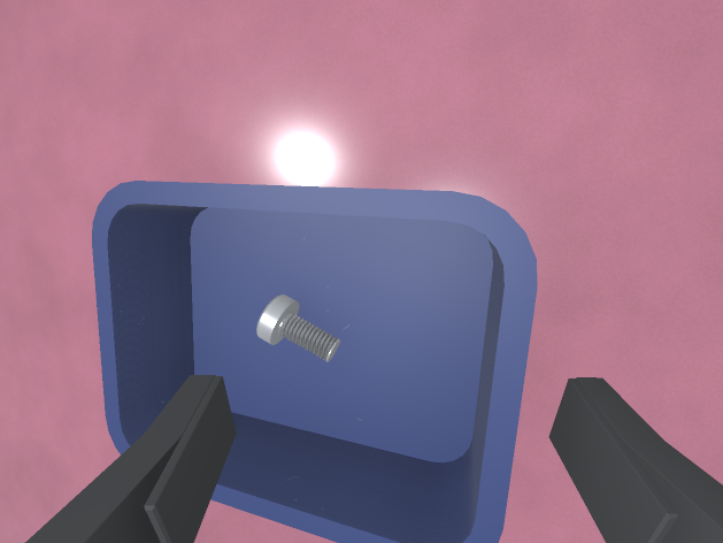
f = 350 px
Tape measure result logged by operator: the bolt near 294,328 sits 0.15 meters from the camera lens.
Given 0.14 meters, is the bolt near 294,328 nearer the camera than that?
no

